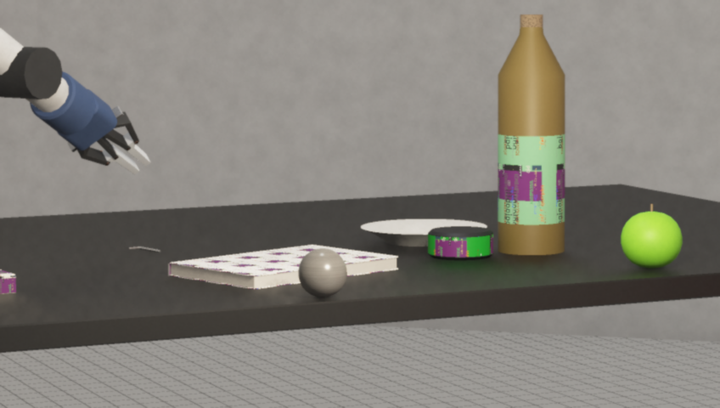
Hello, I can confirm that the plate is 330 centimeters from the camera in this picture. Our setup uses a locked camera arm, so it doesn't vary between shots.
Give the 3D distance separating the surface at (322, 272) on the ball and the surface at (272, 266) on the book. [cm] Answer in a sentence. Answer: I get 19 centimeters.
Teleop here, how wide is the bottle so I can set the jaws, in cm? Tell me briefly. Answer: 9 centimeters
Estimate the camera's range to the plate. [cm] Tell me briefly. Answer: 330 centimeters, as you mentioned.
